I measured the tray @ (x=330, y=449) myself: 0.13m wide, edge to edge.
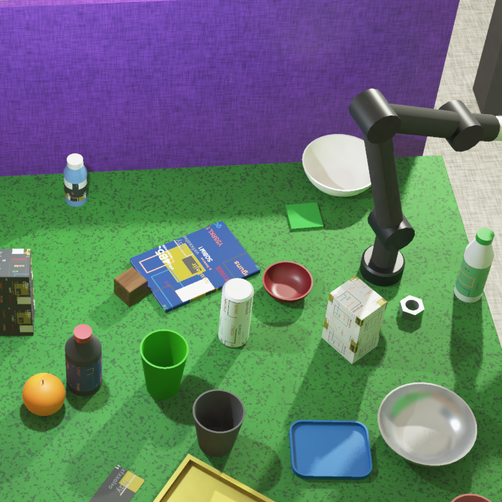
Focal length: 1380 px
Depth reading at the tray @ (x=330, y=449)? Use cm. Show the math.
Real span ~ 13.0 cm (given)
Opposite edges: (290, 449), (369, 450)
Span in pixels = sqrt((369 - 290)**2 + (450 - 449)**2) = 79 px
Distance from the camera = focal length * real span / span in pixels = 1380 * 13.0 / 79 = 227.1 cm
